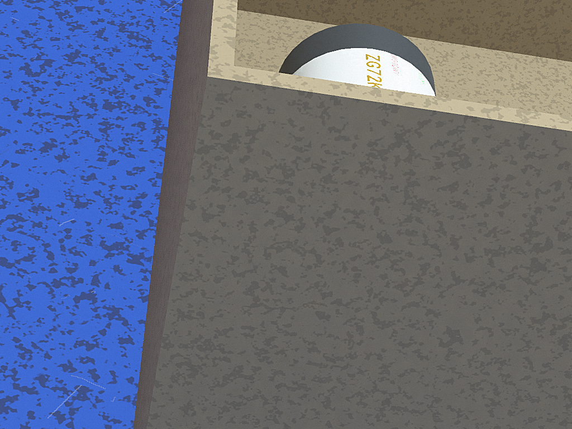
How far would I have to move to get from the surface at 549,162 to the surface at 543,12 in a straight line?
33.7 centimeters
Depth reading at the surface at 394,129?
24 centimeters
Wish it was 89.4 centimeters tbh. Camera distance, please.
24 centimeters
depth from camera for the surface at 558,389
28.1 centimeters
